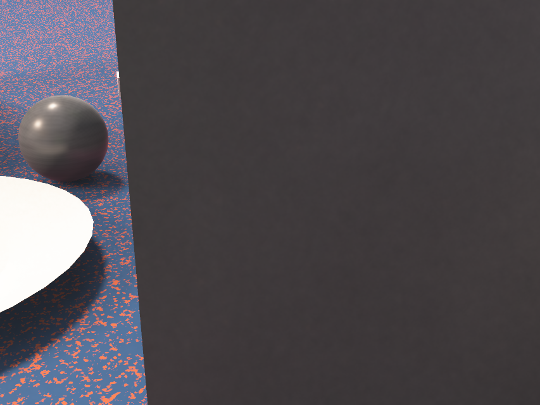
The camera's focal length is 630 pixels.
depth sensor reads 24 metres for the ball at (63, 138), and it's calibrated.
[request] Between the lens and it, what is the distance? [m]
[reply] I think there's been a mix-up: it looks like 0.339 metres, not 24 metres.
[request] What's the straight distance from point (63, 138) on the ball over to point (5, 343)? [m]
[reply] 0.147 metres
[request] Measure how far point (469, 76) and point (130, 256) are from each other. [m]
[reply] 0.183 metres
